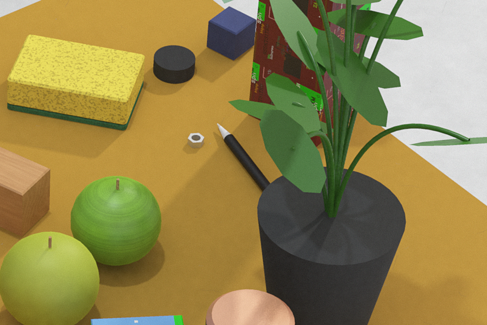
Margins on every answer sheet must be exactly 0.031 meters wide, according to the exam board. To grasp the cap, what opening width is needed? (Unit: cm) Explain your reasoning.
Distance: about 208.3 cm
Edges: (153, 63), (194, 65)
Span in the image = sqrt((194 - 153)^2 + (65 - 63)^2) = 41 px
Focal length: about 2270 px
True span = distance * span in the image / focal length = 208.3 * 41 / 2270 = 3.8 cm
